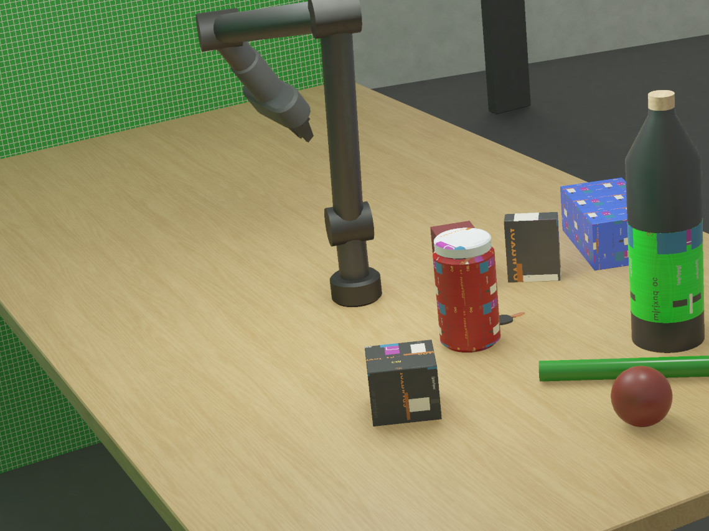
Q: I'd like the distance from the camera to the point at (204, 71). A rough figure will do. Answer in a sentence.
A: It's about 3 m away.
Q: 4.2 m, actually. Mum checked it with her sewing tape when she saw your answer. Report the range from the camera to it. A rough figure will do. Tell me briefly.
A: 4.2 m, going by the figure you gave.
